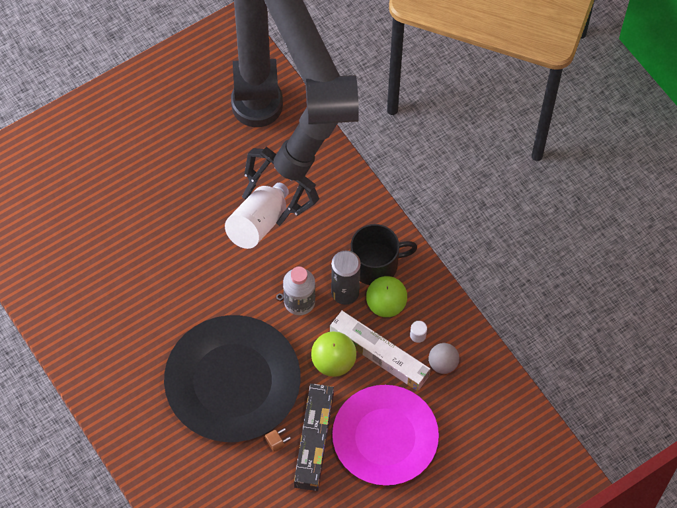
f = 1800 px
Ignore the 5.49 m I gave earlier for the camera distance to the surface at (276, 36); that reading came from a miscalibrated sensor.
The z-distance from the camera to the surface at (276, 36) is 4.61 m.
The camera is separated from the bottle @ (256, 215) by 3.17 m.
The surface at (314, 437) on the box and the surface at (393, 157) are 1.35 m apart.
